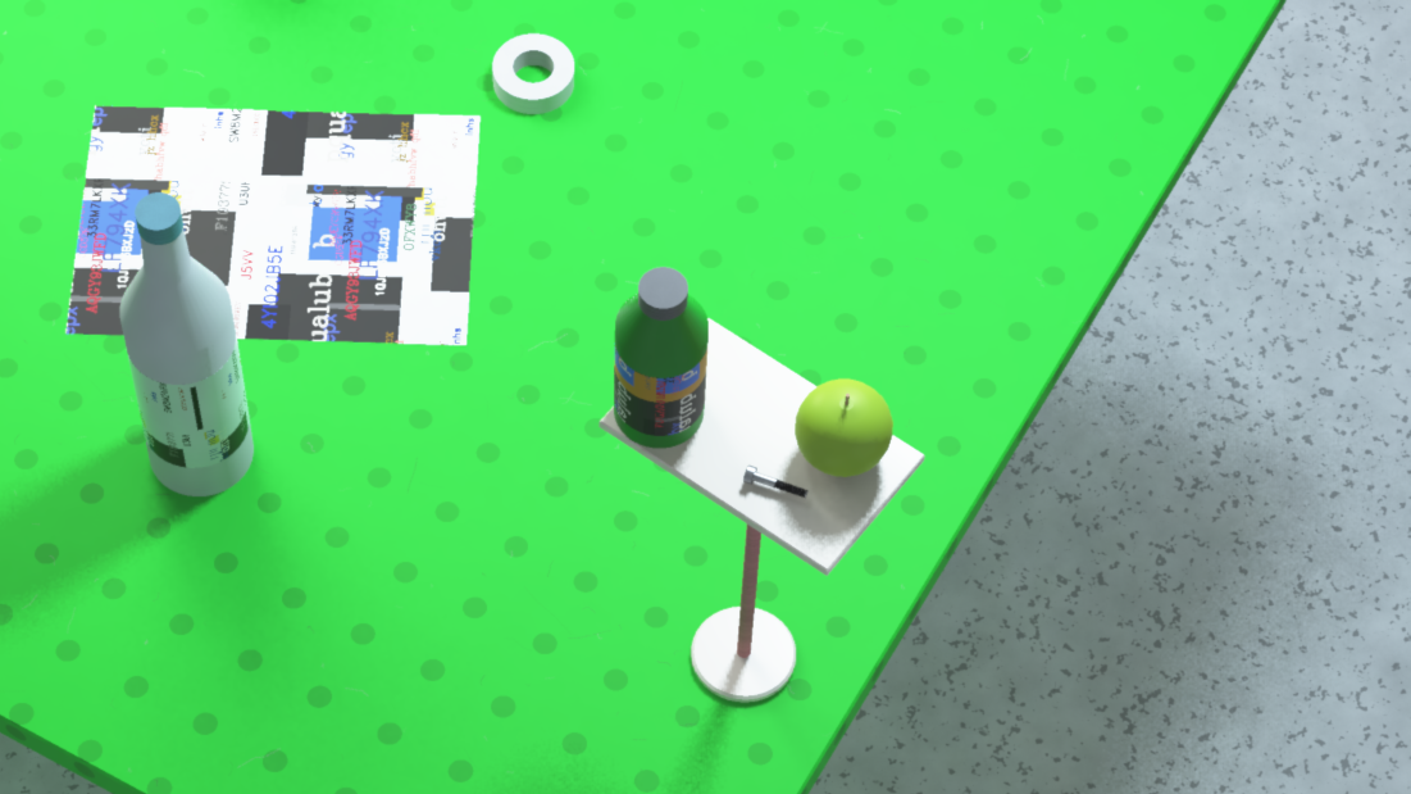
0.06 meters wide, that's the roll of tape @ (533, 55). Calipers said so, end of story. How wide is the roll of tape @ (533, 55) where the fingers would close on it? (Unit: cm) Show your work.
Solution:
Physical size ≈ 6.0 cm, as given
No estimate is needed, so the answer is 6.0 cm.
